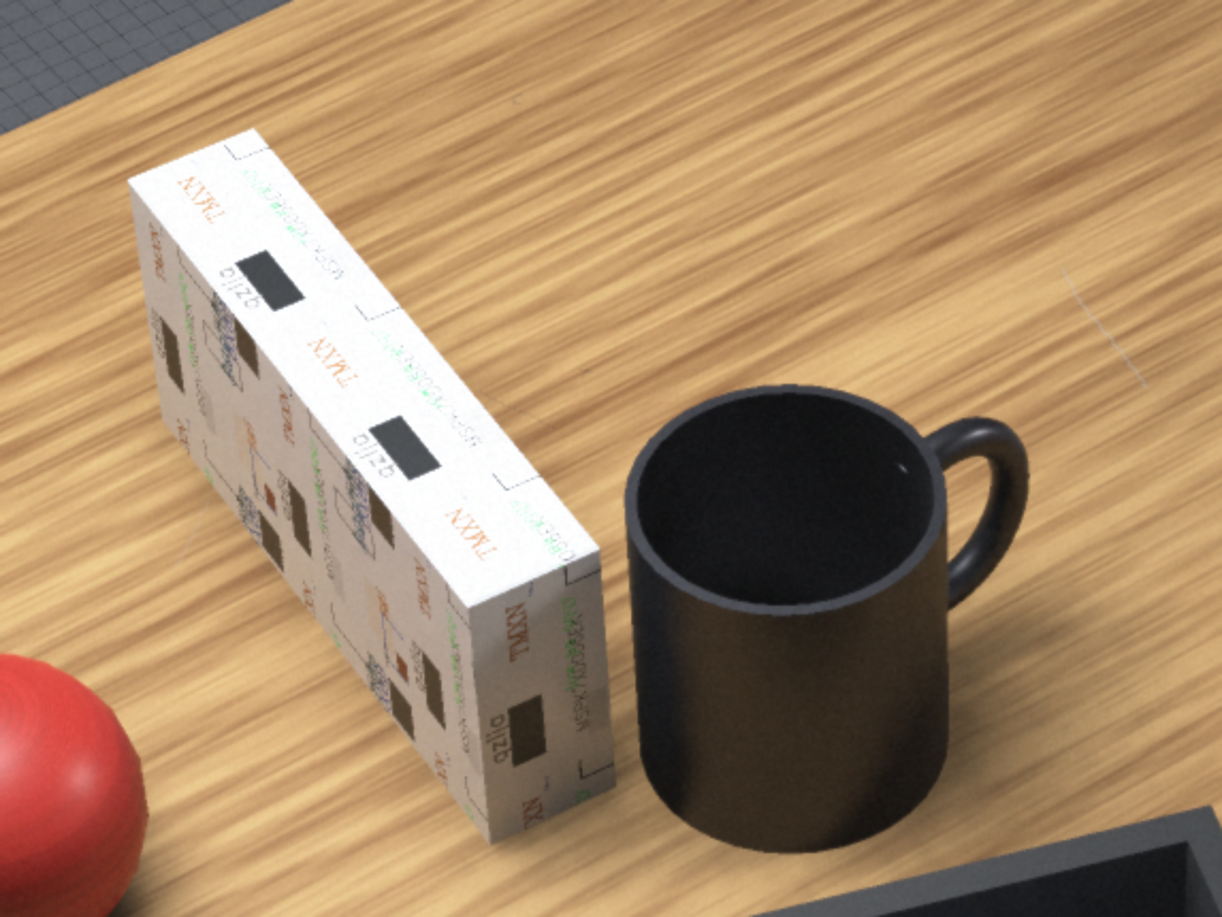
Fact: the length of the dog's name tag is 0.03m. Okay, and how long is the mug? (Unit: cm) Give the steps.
Distance ≈ 146.2 cm
Edges: (760, 851), (845, 392)
Apparent size = √((845 − 760)² + (851 − 392)²) = 467 px
Focal length ≈ 5940 px
Actual size = distance × apparent size / focal length = 146.2 × 467 / 5940 = 11.5 cm
